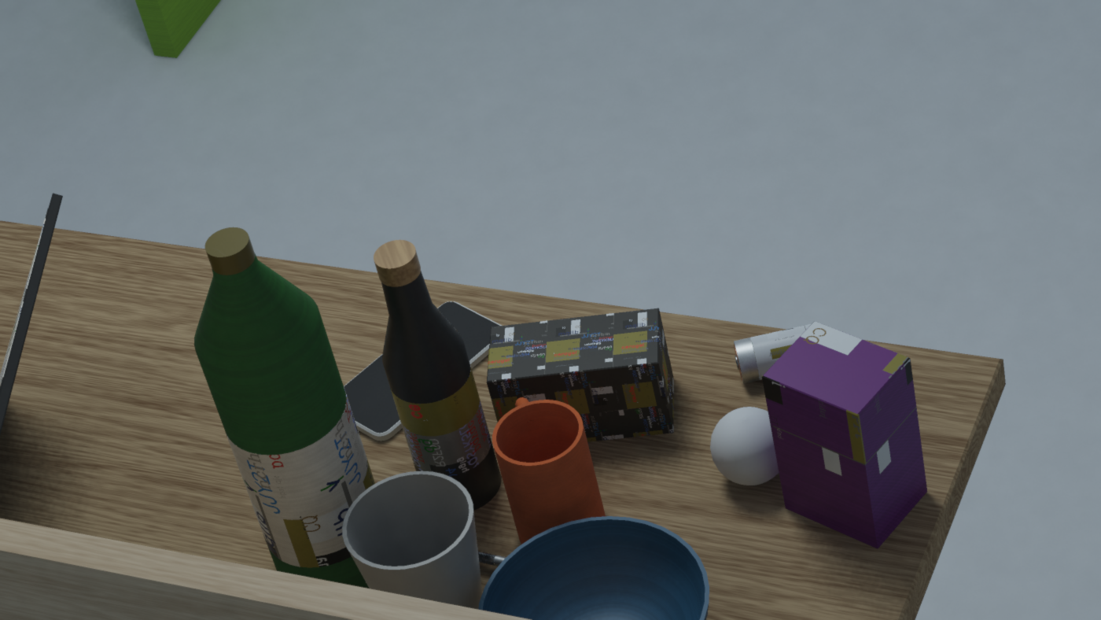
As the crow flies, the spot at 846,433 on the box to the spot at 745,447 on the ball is 0.4 ft.
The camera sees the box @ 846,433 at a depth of 6 ft.
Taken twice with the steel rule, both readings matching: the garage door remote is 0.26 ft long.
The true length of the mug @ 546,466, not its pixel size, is 0.3 ft.
